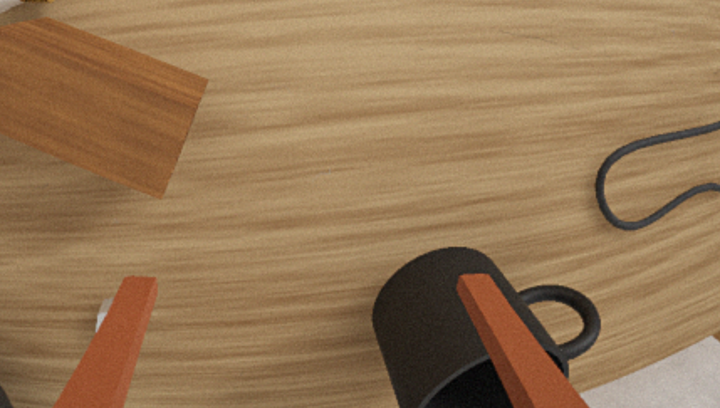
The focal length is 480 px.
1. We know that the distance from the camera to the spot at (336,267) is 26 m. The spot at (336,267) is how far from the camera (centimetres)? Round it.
I think there's been a mix-up: it looks like 26 cm, not 26 m.
